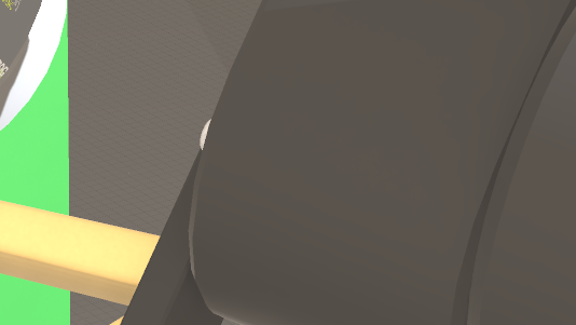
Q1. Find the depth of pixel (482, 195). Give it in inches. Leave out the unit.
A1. 20.3

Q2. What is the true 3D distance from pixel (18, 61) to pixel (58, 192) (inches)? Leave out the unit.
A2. 34.4

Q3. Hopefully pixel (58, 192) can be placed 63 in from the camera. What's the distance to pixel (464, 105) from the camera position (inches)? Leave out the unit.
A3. 20.4

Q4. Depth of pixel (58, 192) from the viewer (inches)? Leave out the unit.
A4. 58.3

